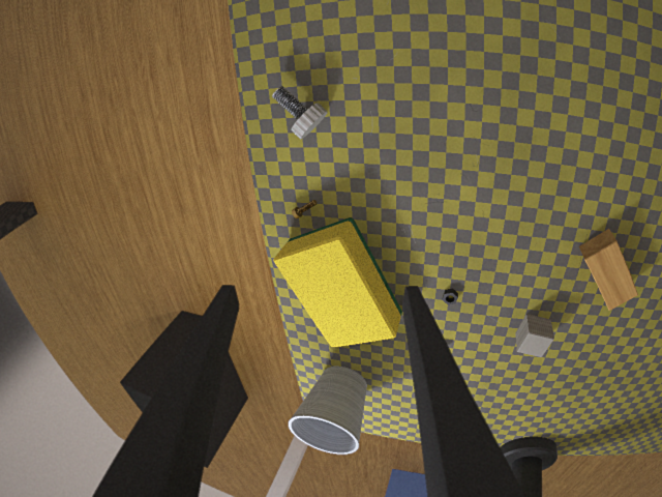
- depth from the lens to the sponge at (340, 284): 0.3 meters
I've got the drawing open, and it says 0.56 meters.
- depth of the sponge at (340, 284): 0.56 meters
